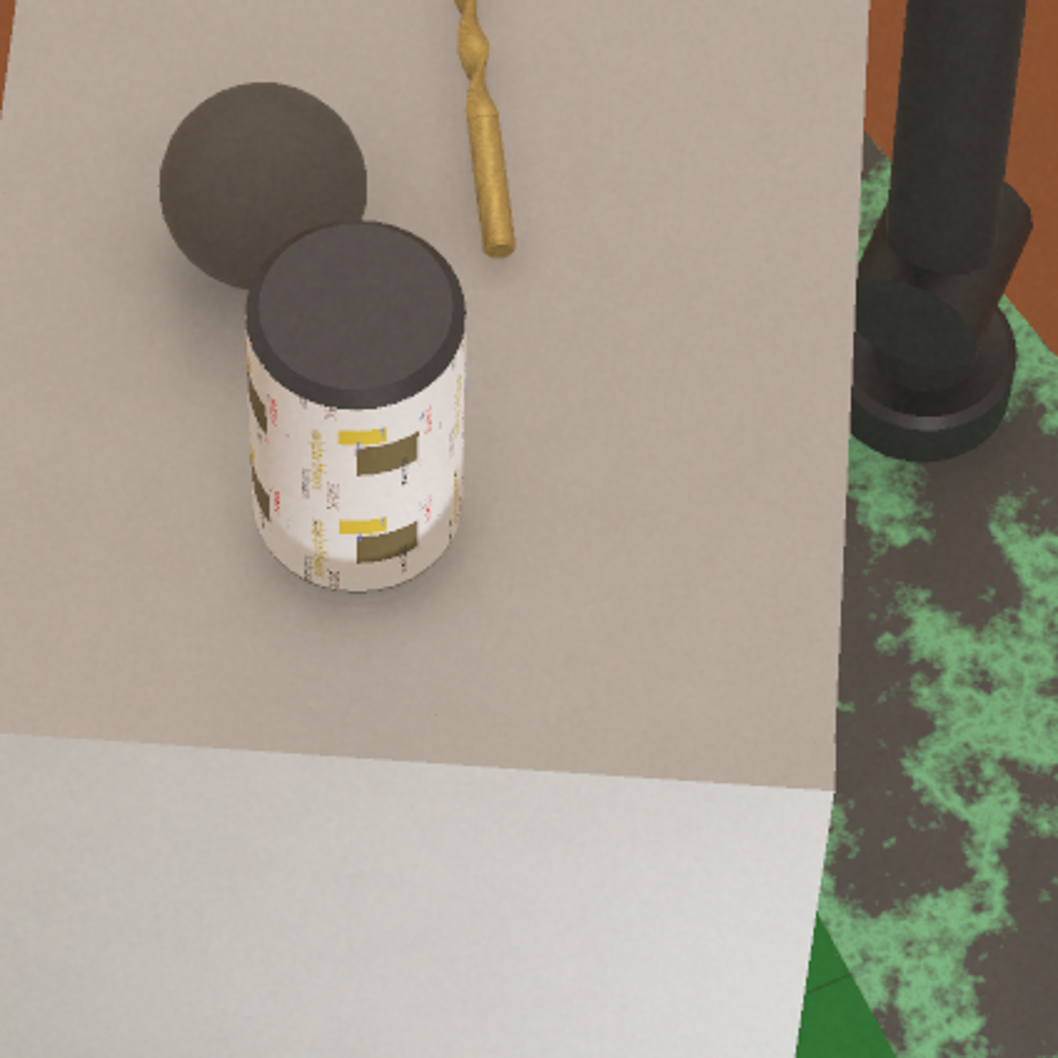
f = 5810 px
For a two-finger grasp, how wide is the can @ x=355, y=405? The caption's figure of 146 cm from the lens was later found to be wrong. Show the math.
Distance ~ 174.7 cm
Endpoints: (250, 406), (462, 406)
Apparent size = 462 - 250 = 212 px
Physical size = distance * apparent size / focal length = 174.7 * 212 / 5810 = 6.4 cm
